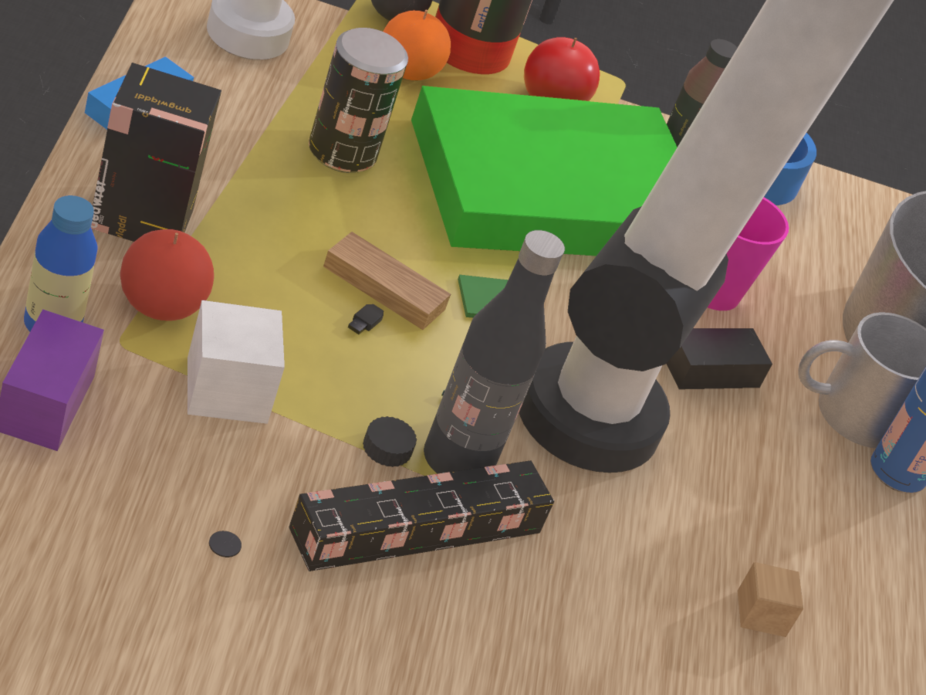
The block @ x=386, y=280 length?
roughly 0.11 metres
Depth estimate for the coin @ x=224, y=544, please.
roughly 1.42 metres
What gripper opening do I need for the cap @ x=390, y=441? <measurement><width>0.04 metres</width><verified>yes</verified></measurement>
0.04 metres
